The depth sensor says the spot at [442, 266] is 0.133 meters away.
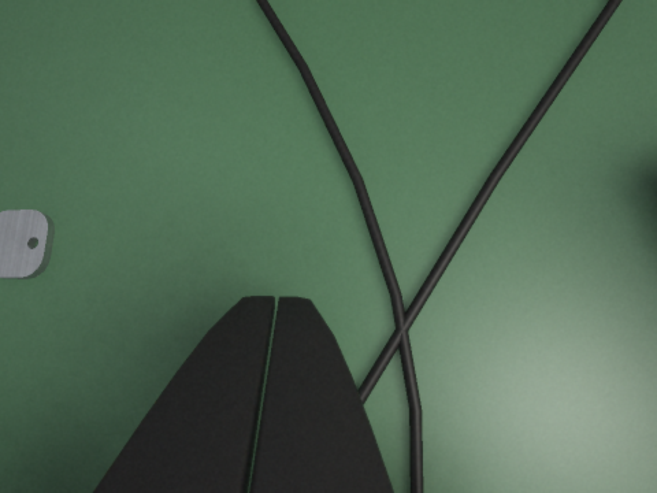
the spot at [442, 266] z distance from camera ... 0.133 meters
